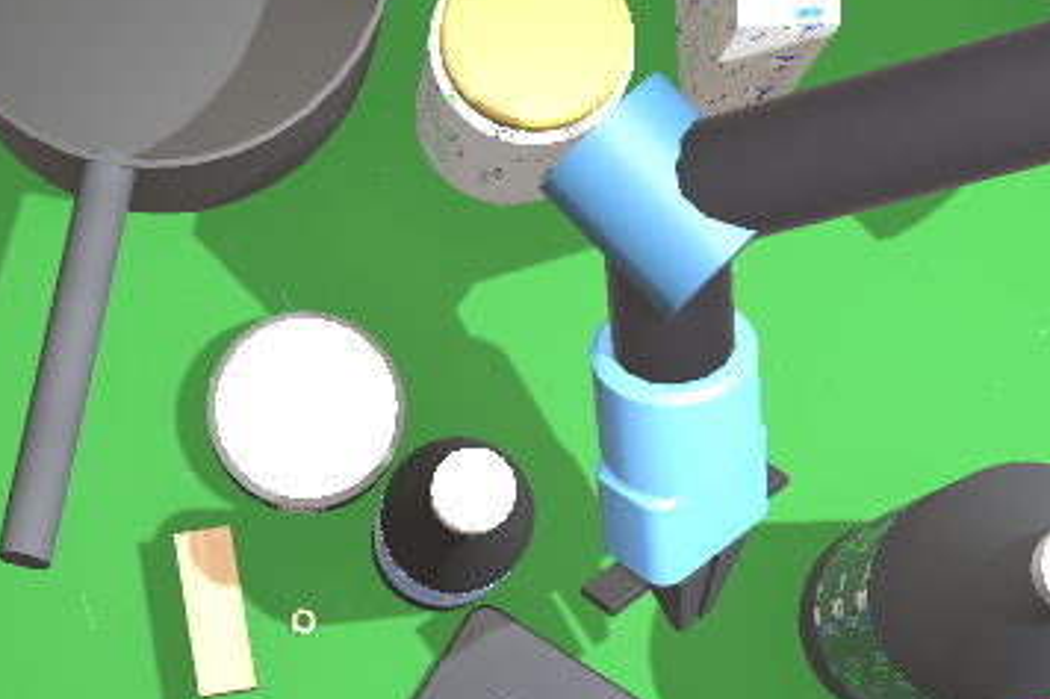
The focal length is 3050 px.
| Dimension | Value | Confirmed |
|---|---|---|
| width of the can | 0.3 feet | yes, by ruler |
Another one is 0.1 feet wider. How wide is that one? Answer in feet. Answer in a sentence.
Going by the figure you gave, it's 0.4 feet.
